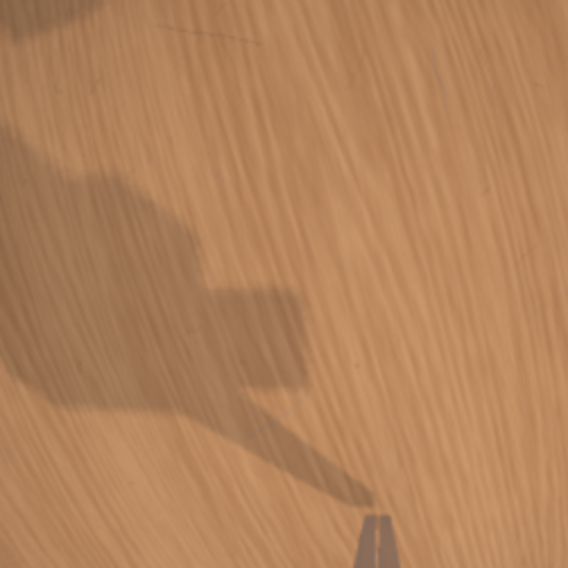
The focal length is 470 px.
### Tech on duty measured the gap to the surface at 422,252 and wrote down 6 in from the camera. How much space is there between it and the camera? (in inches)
6 in

